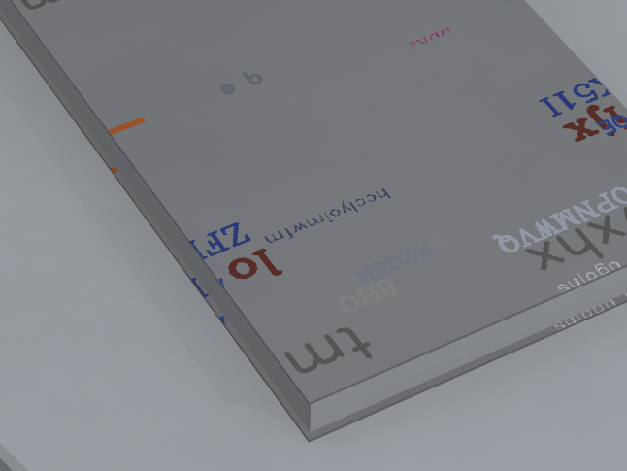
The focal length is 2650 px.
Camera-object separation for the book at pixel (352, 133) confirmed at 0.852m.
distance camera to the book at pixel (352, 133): 0.852m.
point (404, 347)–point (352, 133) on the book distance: 0.092m.
